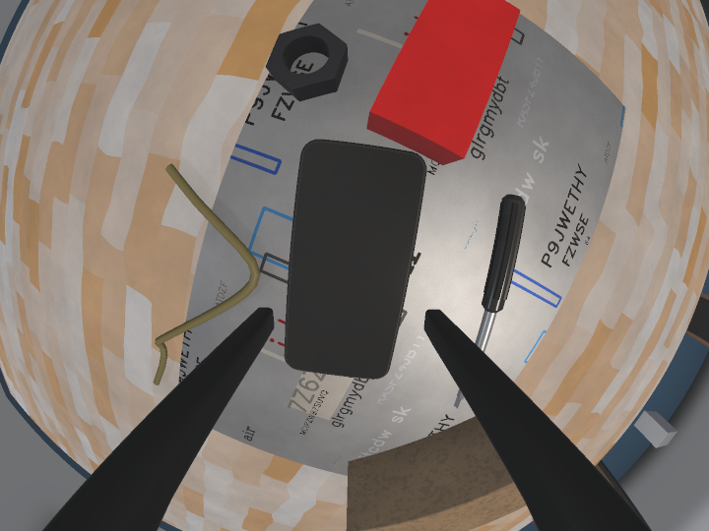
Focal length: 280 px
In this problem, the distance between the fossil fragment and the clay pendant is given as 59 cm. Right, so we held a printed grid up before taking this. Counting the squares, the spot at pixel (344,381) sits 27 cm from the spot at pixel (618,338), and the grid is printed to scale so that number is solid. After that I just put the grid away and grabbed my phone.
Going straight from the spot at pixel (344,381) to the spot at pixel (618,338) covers 27 cm.
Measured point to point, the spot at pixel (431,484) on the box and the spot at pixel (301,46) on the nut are 30 cm apart.
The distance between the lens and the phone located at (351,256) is 15 cm.
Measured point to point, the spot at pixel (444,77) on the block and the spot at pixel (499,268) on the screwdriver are 11 cm apart.
